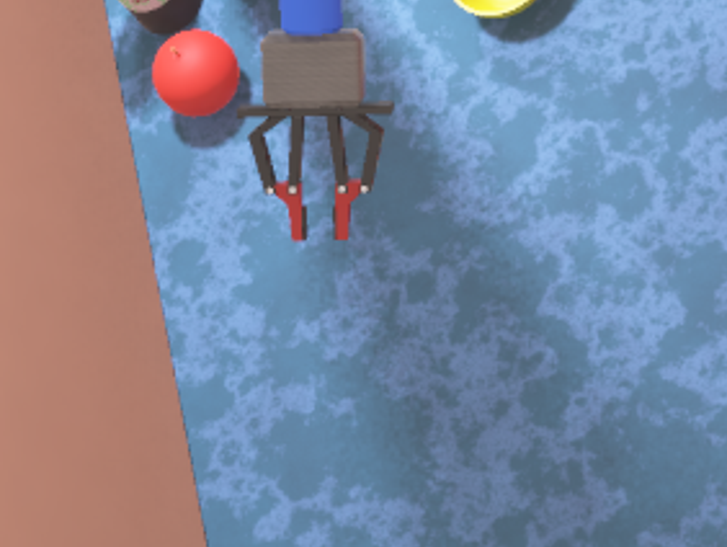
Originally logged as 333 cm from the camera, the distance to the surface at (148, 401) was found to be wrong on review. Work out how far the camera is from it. 353 cm
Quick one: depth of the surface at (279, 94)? 240 cm
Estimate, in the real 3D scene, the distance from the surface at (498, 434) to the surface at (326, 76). 40 cm
